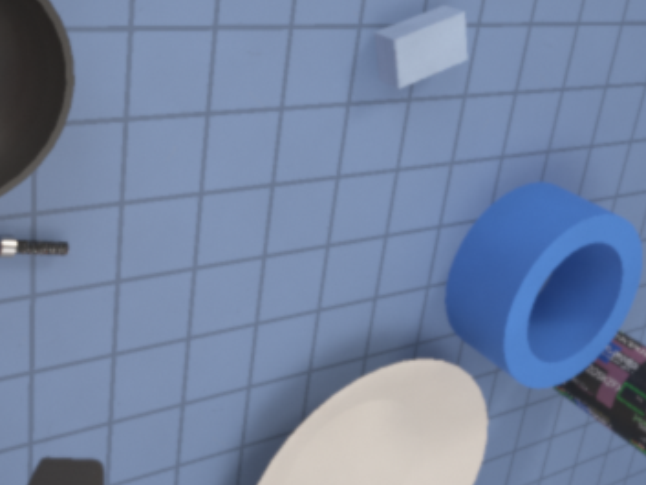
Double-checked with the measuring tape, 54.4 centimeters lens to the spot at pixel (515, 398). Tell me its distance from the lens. 54.4 centimeters
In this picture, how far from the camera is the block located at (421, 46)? 36.6 centimeters
